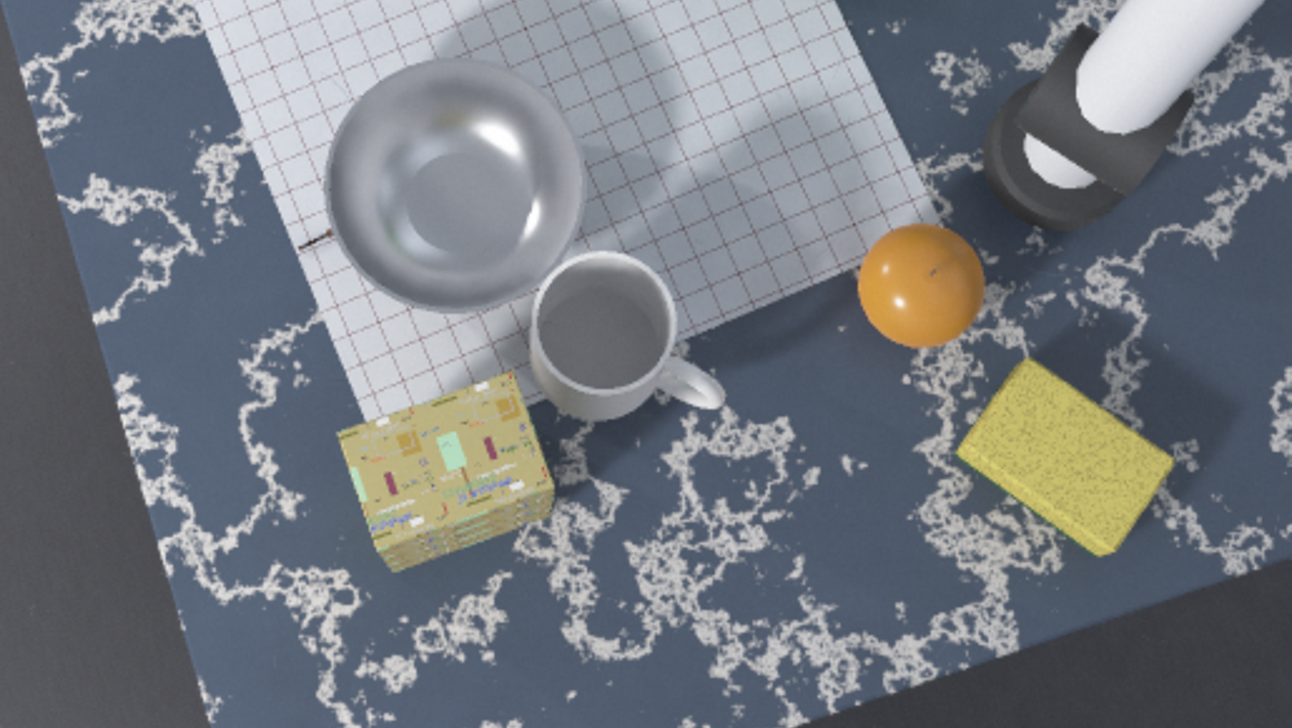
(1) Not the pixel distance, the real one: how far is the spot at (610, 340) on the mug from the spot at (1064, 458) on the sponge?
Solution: 0.25 meters
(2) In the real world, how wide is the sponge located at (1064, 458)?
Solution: 0.07 meters
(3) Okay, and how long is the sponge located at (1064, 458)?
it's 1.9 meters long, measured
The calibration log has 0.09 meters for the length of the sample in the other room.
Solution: About 0.1 meters, going by the photo. Is 1.9 meters a typo?
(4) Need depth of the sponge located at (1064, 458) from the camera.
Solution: 1.26 meters
